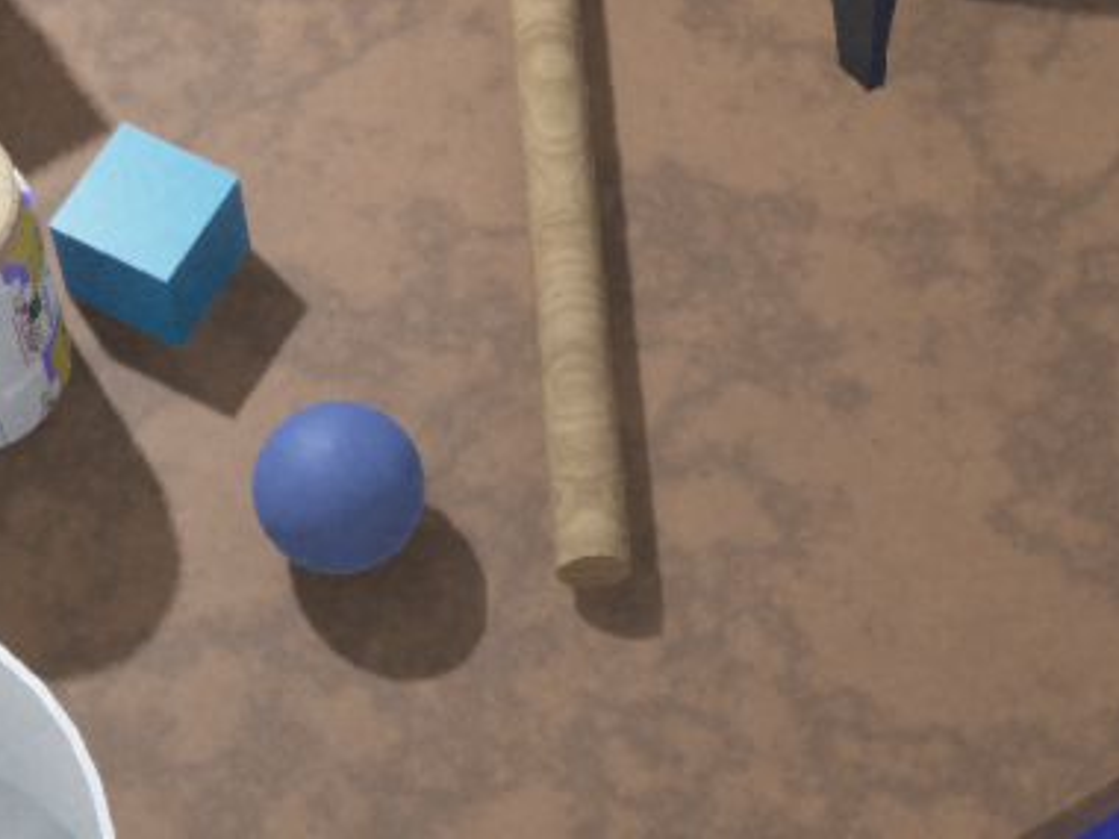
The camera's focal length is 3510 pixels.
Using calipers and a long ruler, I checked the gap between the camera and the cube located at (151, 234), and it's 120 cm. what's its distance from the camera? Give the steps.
Depth ~ 120.0 cm (given)
There's nothing to calculate: the depth is 120.0 cm.
